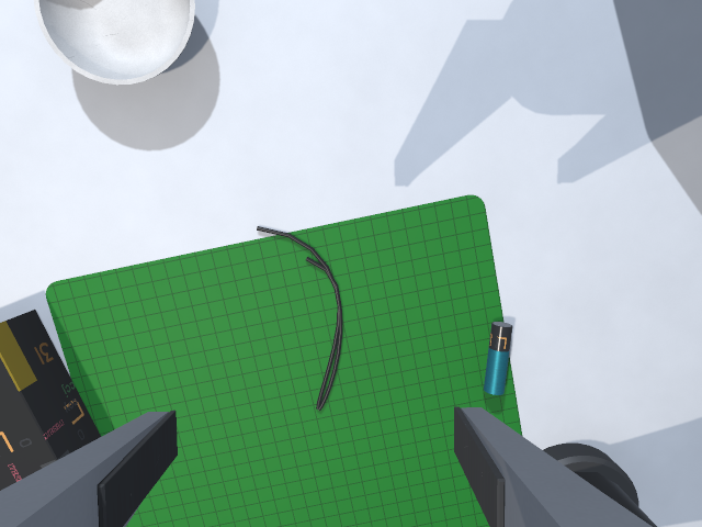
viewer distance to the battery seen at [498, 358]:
333 mm
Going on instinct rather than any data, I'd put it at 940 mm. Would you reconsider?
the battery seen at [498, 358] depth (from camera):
333 mm
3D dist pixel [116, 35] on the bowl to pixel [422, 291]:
262 mm
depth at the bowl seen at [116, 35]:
305 mm
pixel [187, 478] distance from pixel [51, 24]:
317 mm
